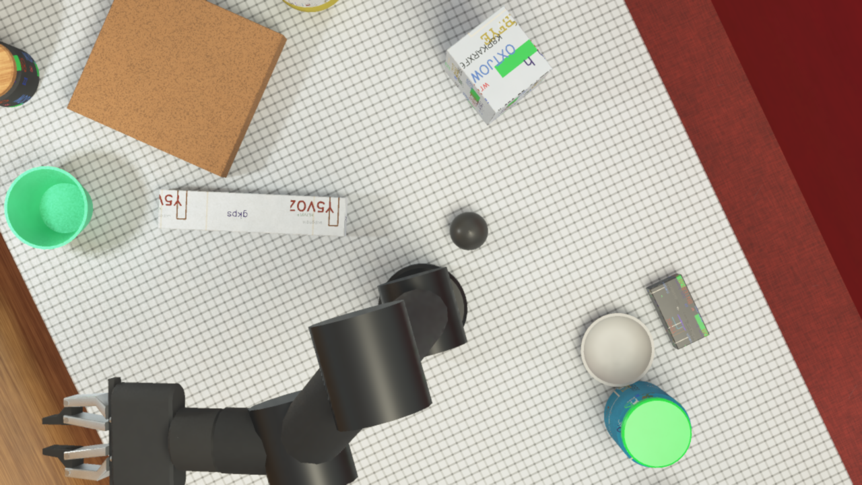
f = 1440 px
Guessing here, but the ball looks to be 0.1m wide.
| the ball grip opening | 0.04m. |
